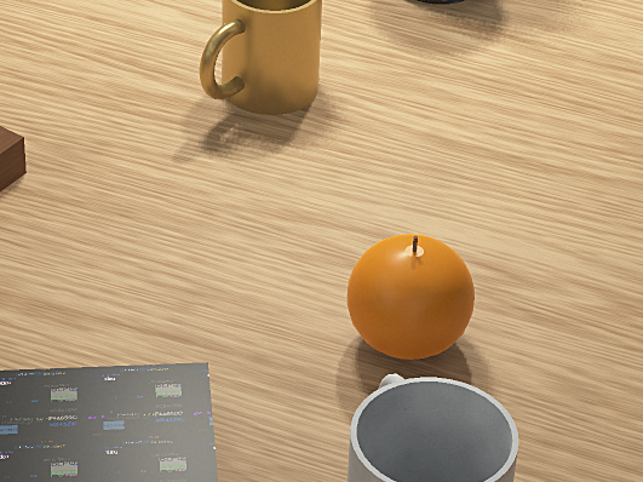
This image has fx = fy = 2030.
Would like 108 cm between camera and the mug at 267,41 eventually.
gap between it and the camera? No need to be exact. 133 cm
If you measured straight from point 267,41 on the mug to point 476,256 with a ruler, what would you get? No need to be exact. 21 cm
